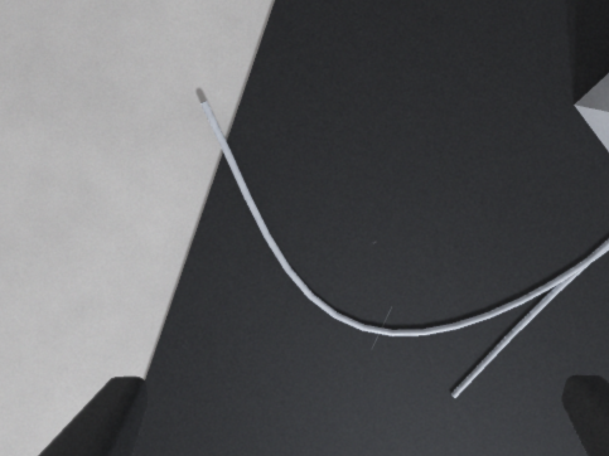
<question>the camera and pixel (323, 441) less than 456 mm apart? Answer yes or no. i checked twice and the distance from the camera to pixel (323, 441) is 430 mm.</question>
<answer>Yes.</answer>
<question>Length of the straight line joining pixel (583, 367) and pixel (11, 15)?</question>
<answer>Approx. 475 mm.</answer>
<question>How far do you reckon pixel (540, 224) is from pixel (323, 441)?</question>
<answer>Approx. 236 mm.</answer>
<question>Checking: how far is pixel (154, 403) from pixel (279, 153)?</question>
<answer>Approx. 209 mm.</answer>
